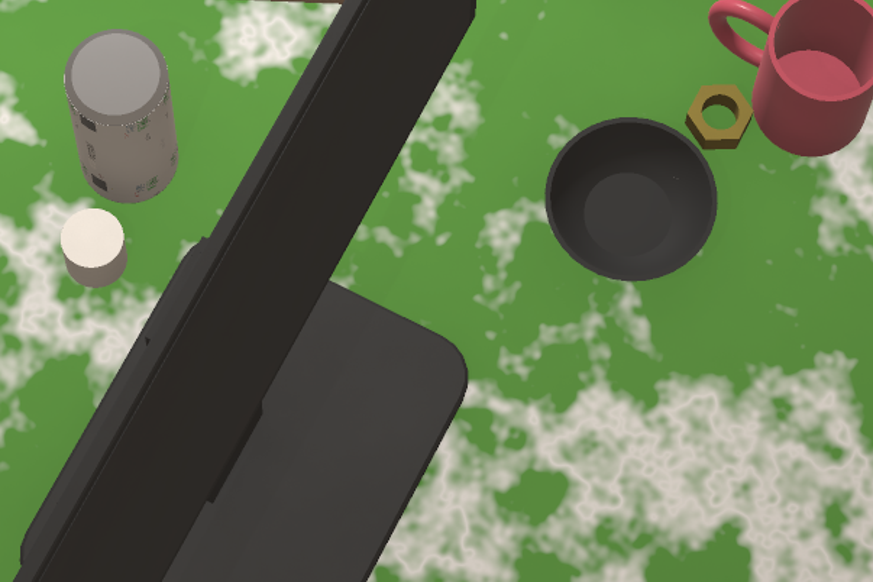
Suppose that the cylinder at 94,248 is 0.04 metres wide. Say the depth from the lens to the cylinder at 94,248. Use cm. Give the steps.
True span = 4.0 cm, as given
Edge pixels: (65, 254), (124, 241)
Span in the image = √((124 − 65)² + (254 − 241)²) = 60 px
Focal length ≈ 3770 px
Distance = focal length × true span ÷ span in the image = 3770 × 4.0 ÷ 60 = 251.3 cm
